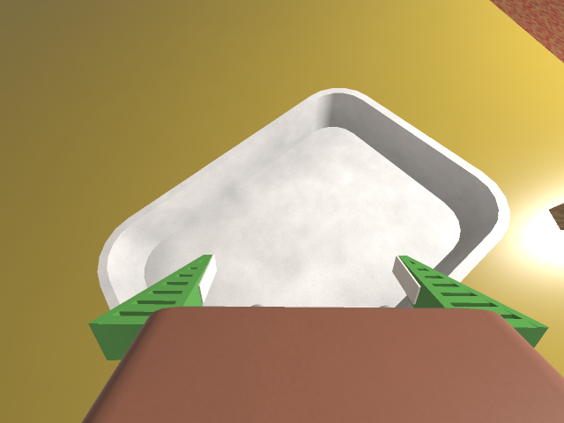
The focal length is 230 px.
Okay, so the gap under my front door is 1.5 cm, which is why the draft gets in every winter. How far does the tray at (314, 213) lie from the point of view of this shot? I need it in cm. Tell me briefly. Estimated at 19.9 cm.
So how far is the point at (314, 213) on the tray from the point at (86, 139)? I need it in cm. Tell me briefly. Approximately 27.2 cm.
